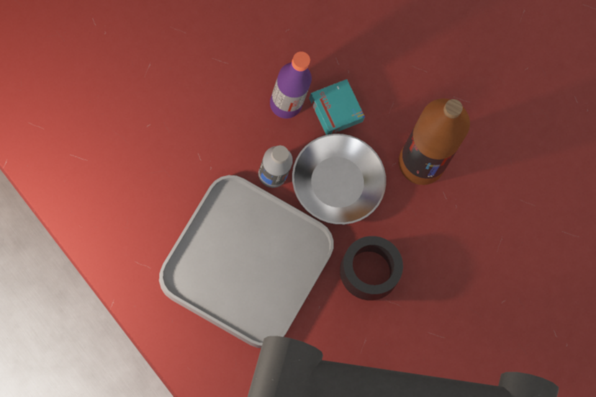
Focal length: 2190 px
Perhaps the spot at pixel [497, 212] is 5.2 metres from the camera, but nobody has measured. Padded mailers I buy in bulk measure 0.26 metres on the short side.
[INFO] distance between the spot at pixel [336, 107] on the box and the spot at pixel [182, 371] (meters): 0.6
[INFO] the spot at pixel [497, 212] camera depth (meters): 4.1
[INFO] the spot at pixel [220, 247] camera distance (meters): 4
